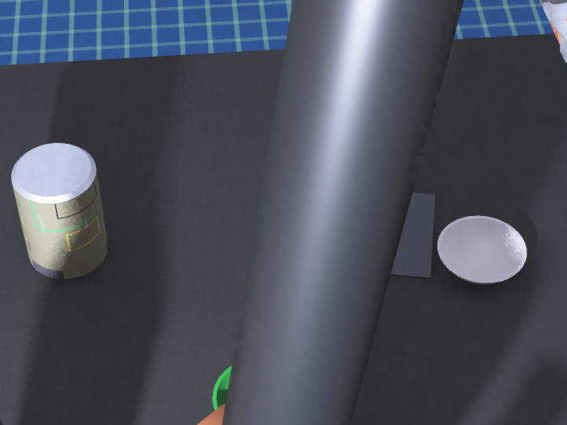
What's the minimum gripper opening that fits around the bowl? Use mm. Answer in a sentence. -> I'd estimate 81 mm.
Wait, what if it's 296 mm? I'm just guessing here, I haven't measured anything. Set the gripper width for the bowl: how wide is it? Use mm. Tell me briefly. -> 81 mm wide.
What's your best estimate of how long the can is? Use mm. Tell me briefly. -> around 126 mm
